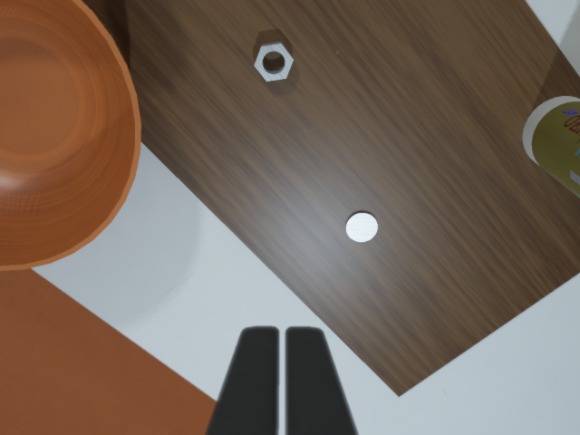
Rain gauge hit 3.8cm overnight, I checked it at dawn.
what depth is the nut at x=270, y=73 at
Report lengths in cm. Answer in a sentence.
The nut at x=270, y=73 sits 35.4cm from the camera.

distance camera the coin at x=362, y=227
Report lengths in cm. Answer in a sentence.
The depth of the coin at x=362, y=227 is 39.9cm.

